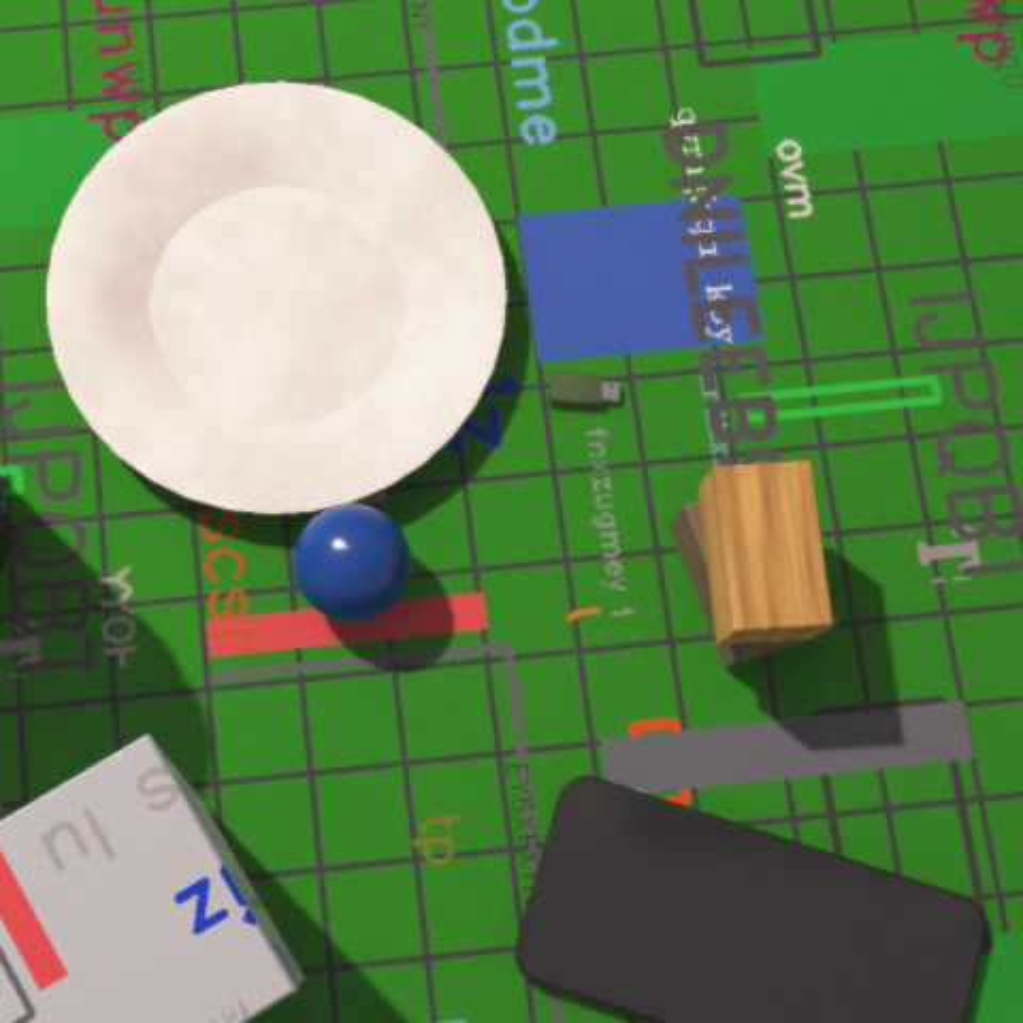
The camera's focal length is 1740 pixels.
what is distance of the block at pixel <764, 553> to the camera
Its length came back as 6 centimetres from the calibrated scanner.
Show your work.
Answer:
Physical size ≈ 6.0 cm (from the question)
Edges: (755, 466), (775, 640)
Size in pixels = √((775 − 755)² + (640 − 466)²) = 175 px
Distance from the camera = focal length × physical size / size in pixels = 1740 × 6.0 / 175 = 59.7 cm
